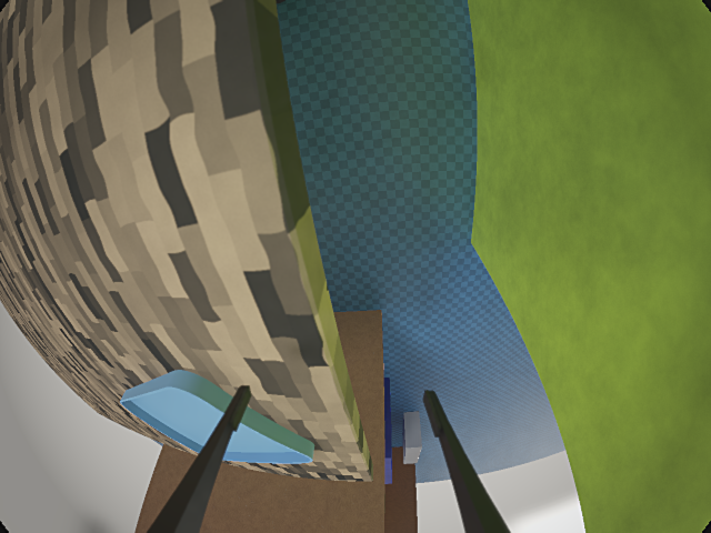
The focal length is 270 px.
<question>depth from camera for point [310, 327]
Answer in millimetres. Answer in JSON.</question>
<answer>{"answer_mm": 122}</answer>
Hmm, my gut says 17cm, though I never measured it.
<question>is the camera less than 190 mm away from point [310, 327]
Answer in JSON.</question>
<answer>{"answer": true}</answer>
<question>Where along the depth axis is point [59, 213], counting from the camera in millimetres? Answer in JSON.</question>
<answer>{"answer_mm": 90}</answer>
